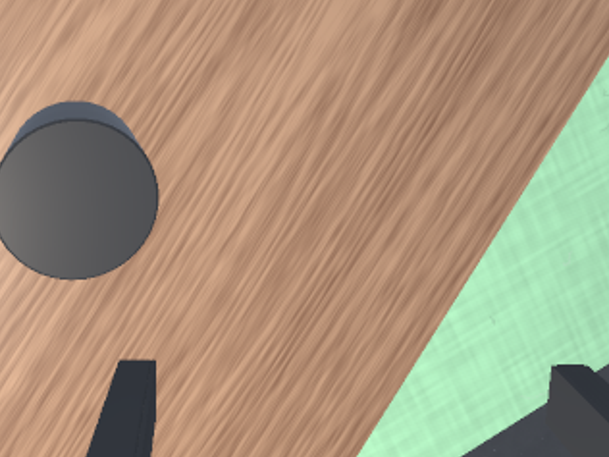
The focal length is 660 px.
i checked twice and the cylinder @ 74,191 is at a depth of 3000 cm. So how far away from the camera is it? That 3000 cm doesn't fit this picture. I'd estimate 17.5 cm.
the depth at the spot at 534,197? About 29.3 cm
